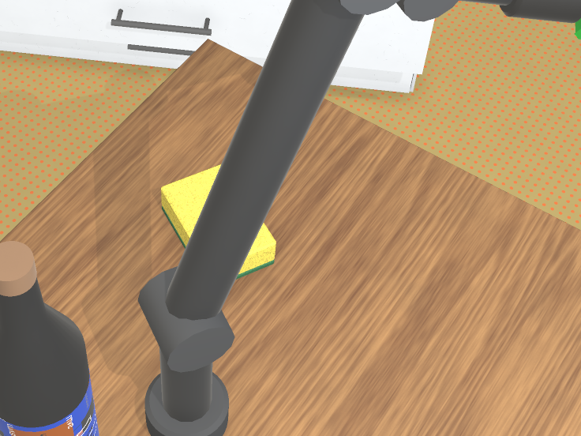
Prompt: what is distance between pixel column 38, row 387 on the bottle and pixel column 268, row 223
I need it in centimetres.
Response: 38.4

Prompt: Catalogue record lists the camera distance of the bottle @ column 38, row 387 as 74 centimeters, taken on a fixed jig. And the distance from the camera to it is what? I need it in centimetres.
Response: 74

